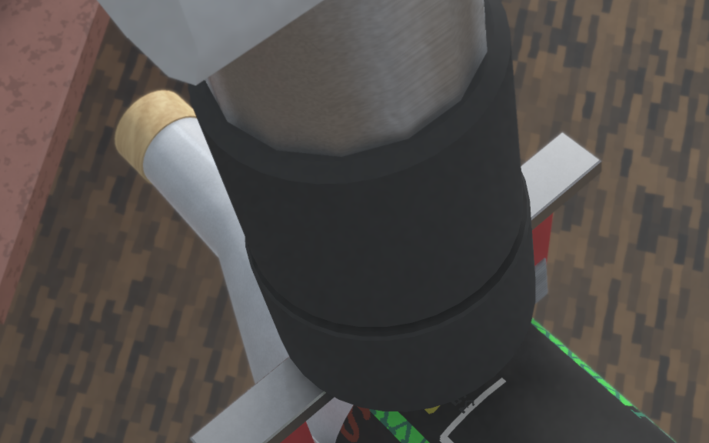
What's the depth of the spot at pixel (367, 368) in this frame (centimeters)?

I'd say 29.8 centimetres.

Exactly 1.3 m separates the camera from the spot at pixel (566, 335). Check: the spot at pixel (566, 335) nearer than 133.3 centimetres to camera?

Yes

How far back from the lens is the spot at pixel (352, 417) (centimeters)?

It's 34.1 centimetres away.

